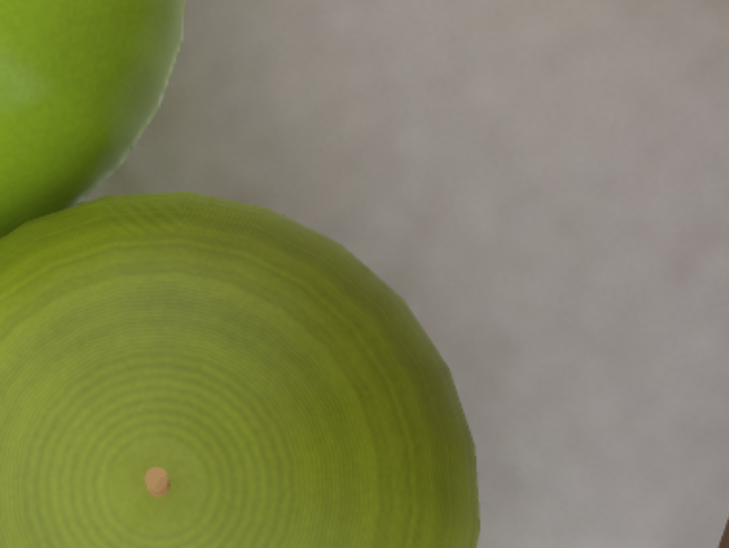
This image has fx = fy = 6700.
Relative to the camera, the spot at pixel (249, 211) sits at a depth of 75.7 cm.
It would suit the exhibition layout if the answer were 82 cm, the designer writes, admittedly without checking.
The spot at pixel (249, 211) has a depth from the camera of 75.7 cm.
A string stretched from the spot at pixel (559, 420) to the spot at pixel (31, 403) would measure 8.8 cm.
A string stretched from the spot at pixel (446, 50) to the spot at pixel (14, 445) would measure 9.6 cm.
